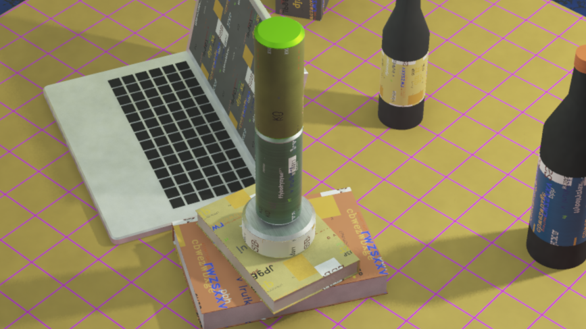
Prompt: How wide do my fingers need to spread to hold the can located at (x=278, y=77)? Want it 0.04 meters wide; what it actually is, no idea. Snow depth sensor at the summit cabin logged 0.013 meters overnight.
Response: roughly 0.05 meters

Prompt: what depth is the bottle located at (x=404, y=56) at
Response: It's roughly 2.02 meters from the lens.

